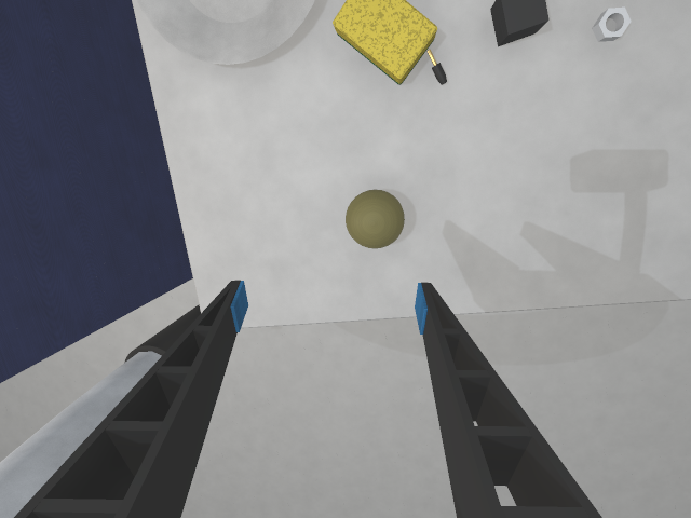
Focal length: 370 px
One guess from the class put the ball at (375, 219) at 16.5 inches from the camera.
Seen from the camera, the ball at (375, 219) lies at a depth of 15.4 inches.
